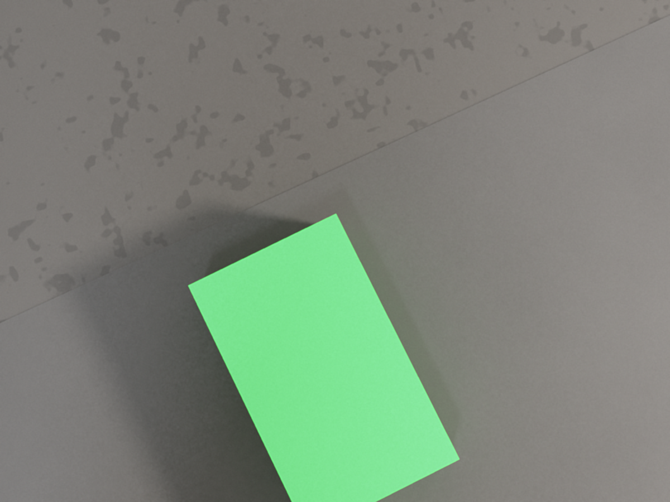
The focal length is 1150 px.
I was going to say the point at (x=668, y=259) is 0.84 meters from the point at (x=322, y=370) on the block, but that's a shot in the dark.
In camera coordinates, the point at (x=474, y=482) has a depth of 0.3 meters.
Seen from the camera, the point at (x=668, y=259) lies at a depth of 0.31 meters.
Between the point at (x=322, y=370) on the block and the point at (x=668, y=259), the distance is 0.1 meters.
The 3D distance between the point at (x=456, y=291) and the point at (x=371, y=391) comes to 0.04 meters.
